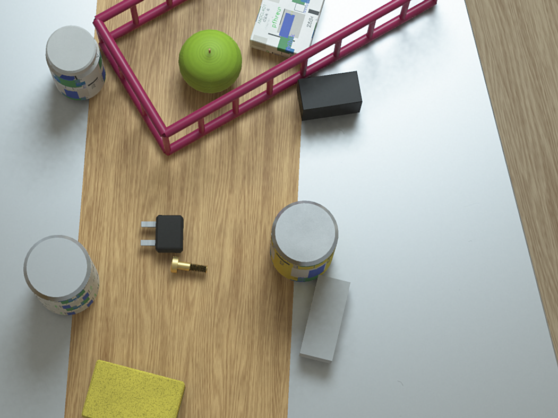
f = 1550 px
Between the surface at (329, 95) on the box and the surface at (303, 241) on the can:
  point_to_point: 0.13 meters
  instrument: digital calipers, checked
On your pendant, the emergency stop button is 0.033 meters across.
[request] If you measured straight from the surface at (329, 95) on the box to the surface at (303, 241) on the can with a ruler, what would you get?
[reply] 0.13 meters, going by the figure you gave.
